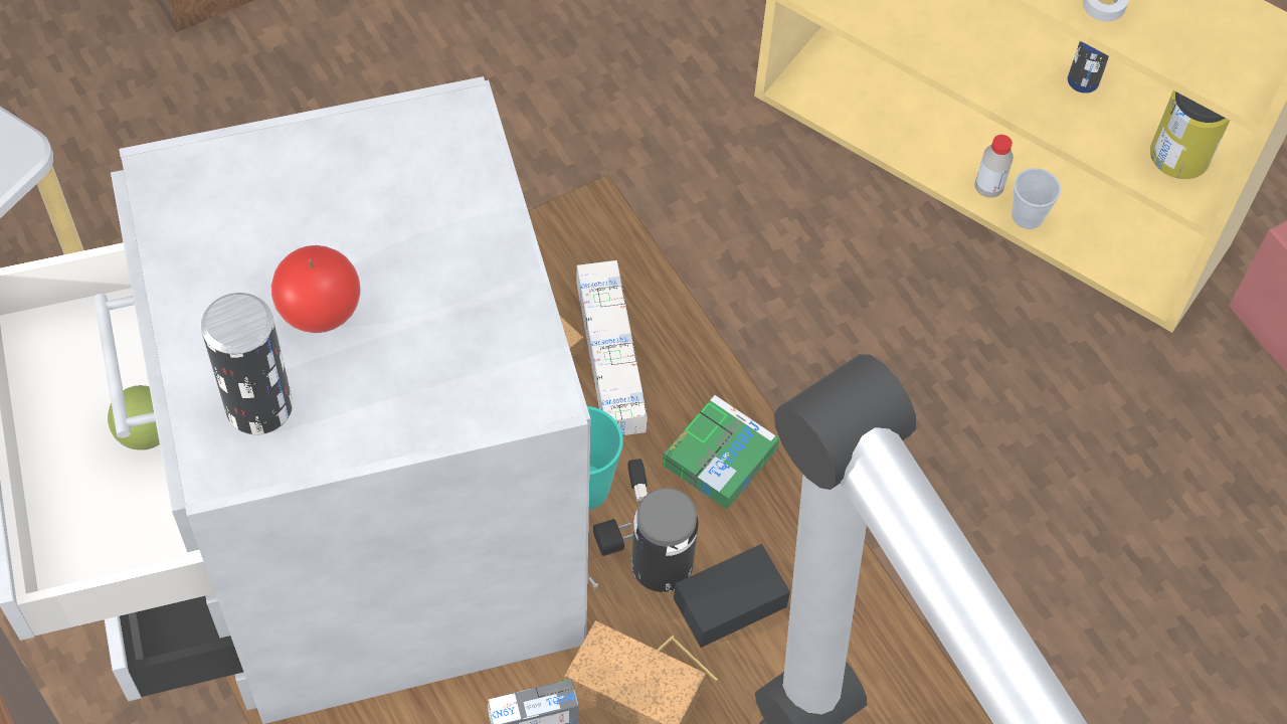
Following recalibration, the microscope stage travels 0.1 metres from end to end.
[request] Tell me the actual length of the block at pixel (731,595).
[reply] 0.11 metres
